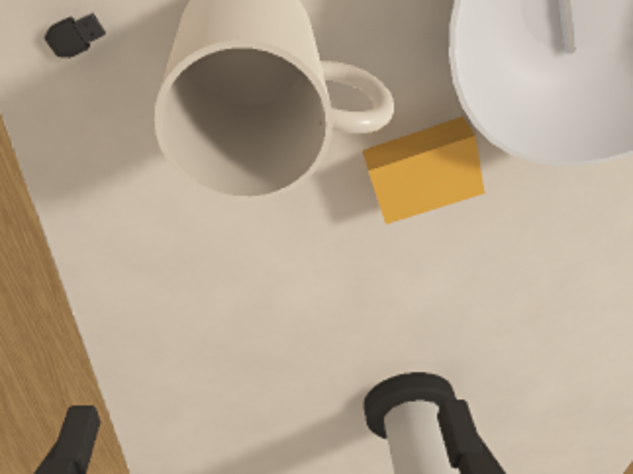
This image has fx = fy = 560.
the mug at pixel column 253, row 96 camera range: 33.3 centimeters
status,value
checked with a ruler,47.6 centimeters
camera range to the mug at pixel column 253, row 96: 47.6 centimeters
